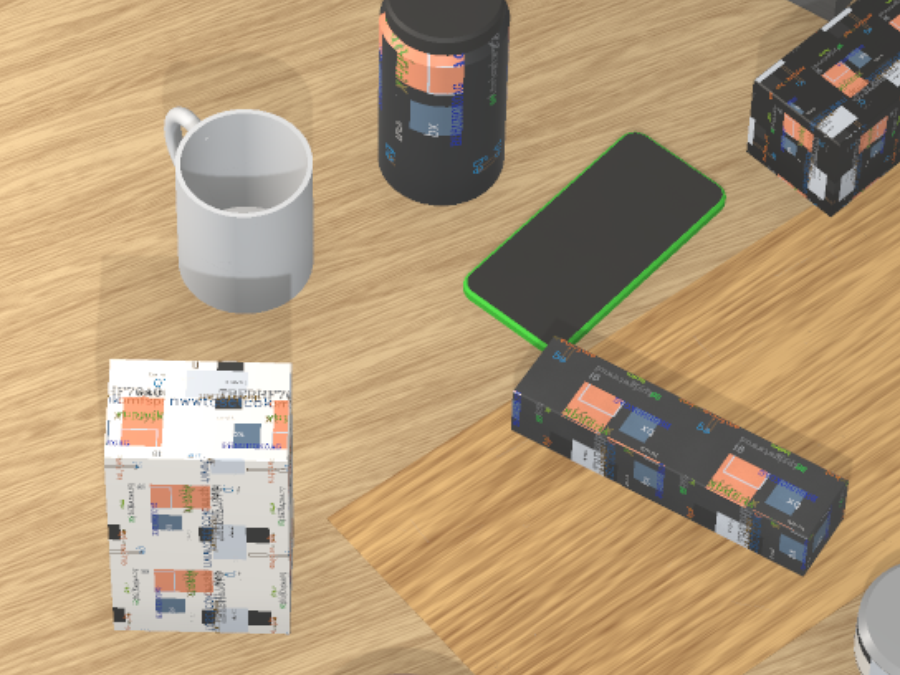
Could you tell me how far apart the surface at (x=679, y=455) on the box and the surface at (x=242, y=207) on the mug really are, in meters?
The Euclidean distance from the surface at (x=679, y=455) on the box to the surface at (x=242, y=207) on the mug measures 0.31 meters.

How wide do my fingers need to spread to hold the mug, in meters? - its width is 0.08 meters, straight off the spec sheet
The true width of the mug is 0.08 meters.

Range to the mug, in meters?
The camera sees the mug at a depth of 3.26 meters.

